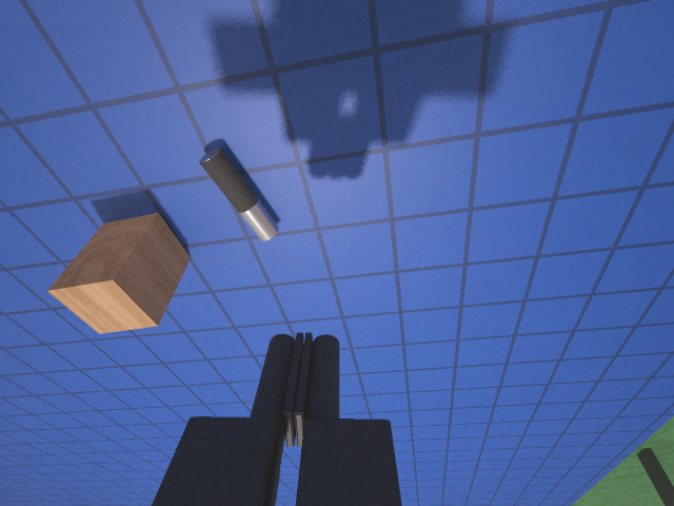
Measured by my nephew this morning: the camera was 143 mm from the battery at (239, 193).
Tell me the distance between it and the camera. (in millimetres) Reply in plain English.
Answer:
From what you told me, 143mm.
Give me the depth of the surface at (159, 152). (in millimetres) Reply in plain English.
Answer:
That's 142mm.
